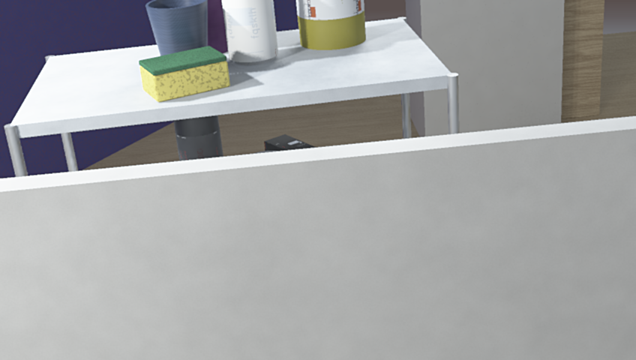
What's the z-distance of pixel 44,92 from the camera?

Pixel 44,92 sits about 43.3 inches away.

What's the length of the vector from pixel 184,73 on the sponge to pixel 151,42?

146.3 inches

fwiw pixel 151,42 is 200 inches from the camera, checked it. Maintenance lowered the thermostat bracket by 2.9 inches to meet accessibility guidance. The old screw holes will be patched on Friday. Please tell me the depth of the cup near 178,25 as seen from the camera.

The camera is 46.5 inches from the cup near 178,25.

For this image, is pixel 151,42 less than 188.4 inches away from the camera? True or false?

False.

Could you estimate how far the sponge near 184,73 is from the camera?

44.4 inches from the camera.

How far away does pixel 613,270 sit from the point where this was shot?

It's 24.7 inches away.

